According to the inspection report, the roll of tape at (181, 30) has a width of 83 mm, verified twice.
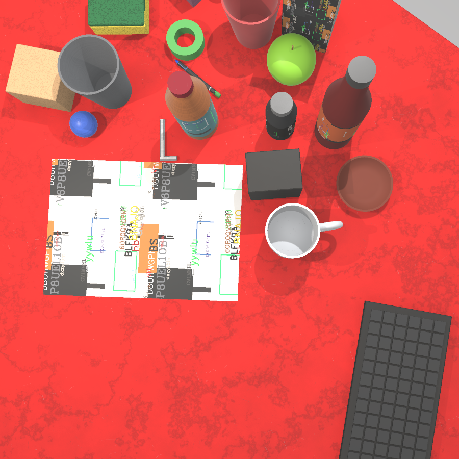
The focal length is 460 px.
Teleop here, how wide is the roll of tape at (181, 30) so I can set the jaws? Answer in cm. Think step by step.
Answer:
Physical span = 8.3 cm (given)
Answer: 8.3 cm
